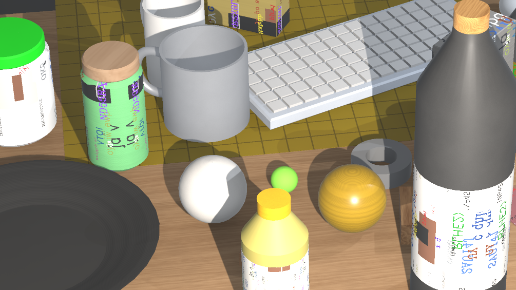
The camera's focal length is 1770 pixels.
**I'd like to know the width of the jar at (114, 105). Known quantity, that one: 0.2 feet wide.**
0.2 feet.

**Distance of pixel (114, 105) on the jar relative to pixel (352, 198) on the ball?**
0.9 feet.

